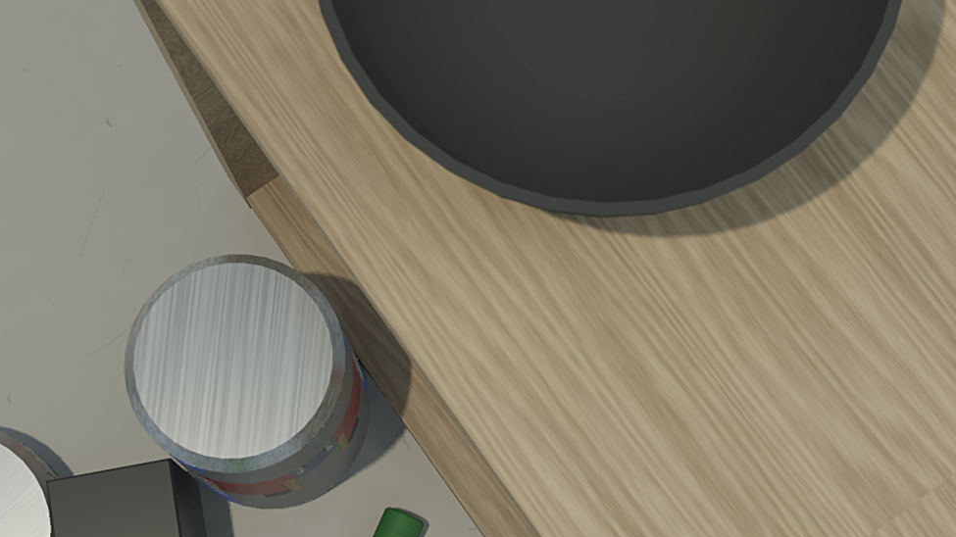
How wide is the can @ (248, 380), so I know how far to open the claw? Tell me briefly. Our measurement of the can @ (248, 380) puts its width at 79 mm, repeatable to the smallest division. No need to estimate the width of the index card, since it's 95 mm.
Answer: 79 mm
